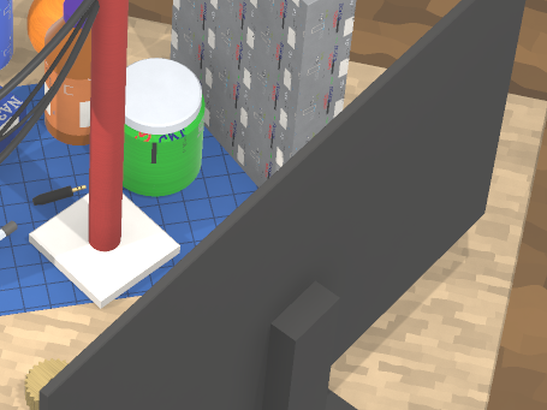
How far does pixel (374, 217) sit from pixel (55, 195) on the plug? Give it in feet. 1.4 feet.
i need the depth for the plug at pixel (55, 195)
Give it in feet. 8.9 feet.
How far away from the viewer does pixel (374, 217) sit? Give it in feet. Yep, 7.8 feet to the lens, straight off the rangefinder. 7.8 feet.
